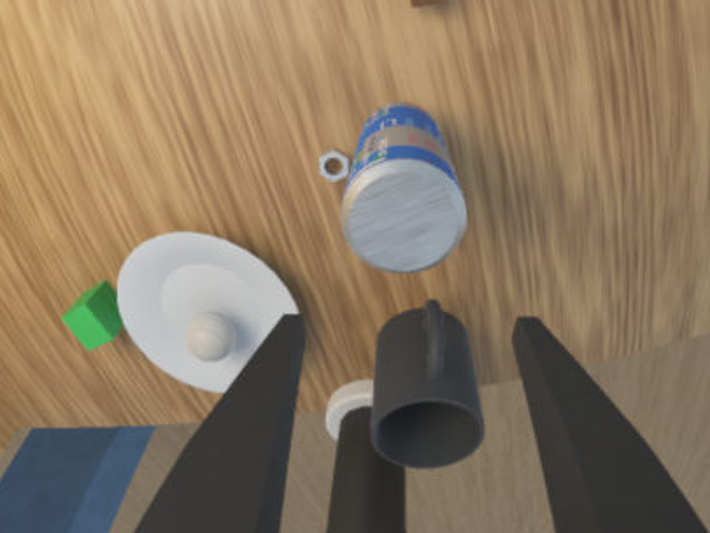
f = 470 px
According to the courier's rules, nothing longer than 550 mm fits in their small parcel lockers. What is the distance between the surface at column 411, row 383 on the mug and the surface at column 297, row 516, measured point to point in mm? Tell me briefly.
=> Roughly 2083 mm in a straight line.
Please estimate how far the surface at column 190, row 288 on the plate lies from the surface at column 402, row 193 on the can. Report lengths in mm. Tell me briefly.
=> Approximately 254 mm.
